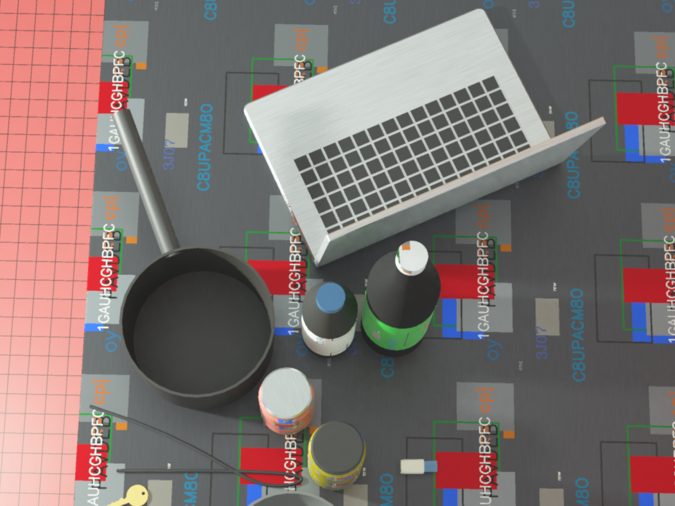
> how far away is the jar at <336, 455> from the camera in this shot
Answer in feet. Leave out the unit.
5
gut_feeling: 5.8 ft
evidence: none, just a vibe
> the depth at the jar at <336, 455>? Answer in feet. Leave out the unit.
5
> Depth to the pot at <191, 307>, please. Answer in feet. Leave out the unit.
5.6
